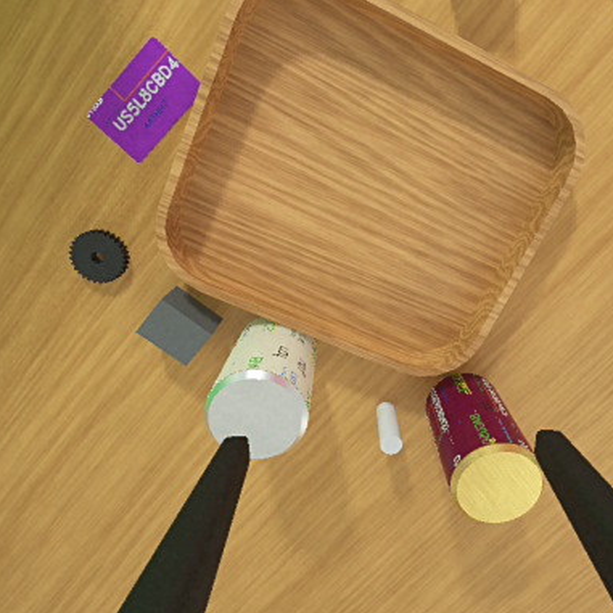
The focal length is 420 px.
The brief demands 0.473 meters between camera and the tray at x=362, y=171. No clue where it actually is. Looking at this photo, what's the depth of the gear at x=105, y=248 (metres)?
0.385
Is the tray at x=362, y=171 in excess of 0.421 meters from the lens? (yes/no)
no
